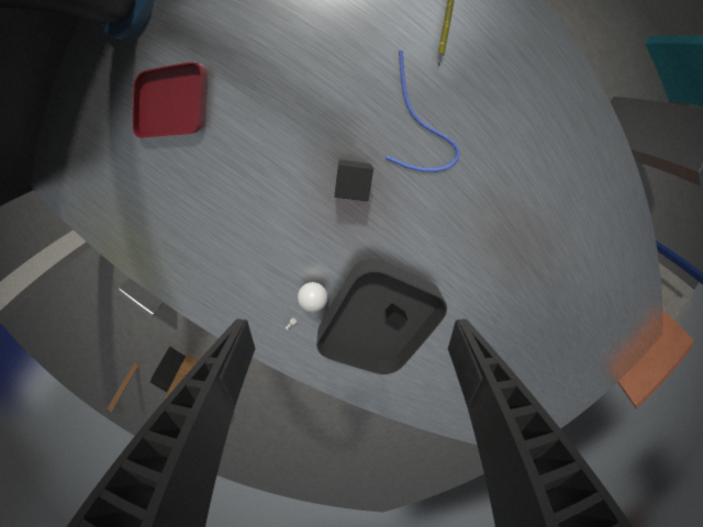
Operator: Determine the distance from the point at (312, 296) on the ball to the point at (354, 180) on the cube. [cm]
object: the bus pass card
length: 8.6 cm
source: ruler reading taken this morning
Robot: 16.7
